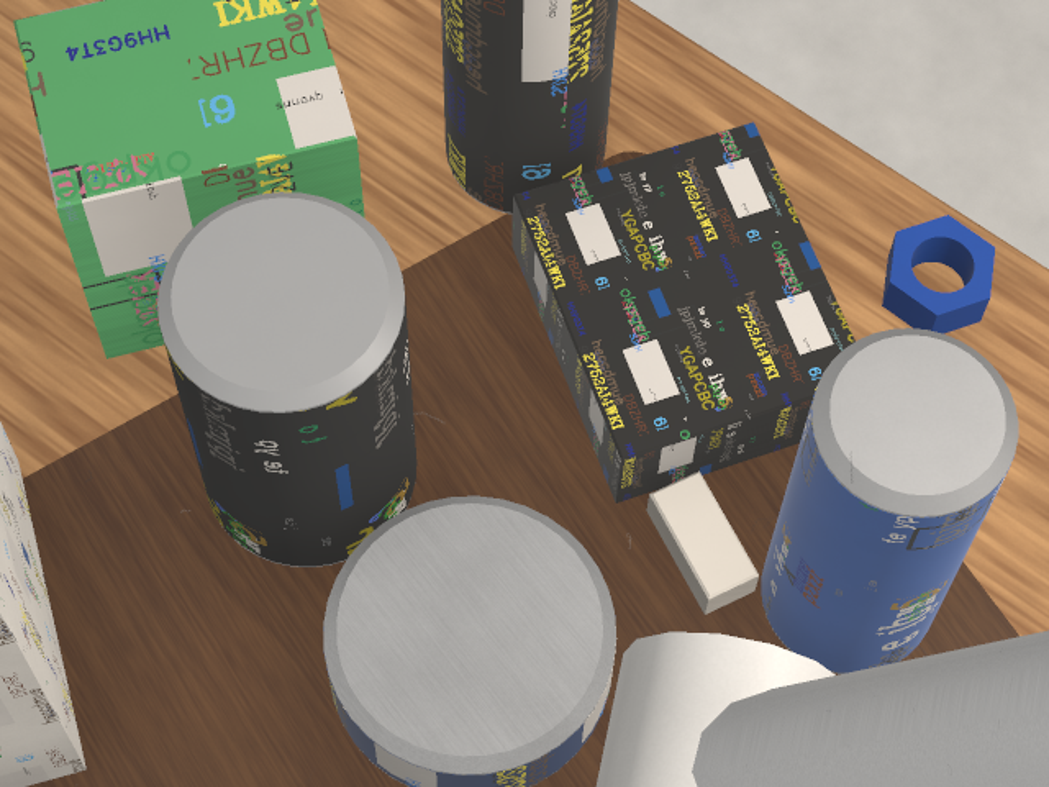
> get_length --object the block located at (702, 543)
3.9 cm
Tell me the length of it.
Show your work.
True size ~ 3.9 cm, as given
So the length is 3.9 cm.
